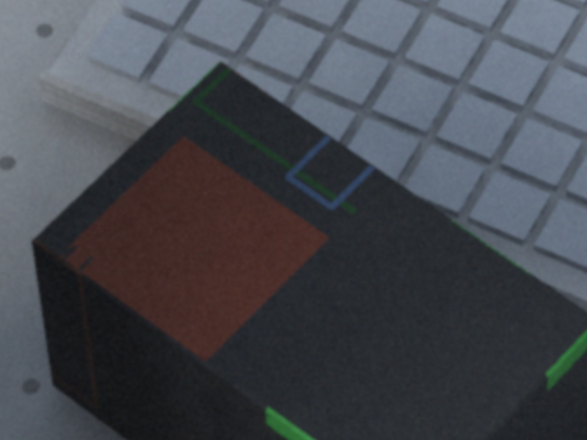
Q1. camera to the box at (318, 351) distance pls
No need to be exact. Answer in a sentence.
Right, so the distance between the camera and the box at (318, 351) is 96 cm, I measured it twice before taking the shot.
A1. The depth is 96 cm.

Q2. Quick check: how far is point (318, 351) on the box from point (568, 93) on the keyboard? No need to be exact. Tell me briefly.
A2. Straight line: 14 cm.

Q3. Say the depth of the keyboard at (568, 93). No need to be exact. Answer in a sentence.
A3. It's 106 cm away.

